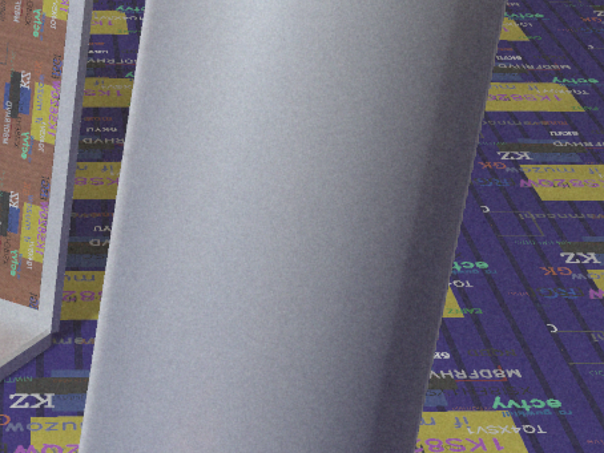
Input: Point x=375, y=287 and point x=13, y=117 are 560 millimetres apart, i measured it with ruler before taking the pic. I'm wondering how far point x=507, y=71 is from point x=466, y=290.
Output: 369 millimetres.
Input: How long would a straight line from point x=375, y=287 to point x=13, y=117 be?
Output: 560 millimetres.
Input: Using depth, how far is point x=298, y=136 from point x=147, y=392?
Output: 53 millimetres.
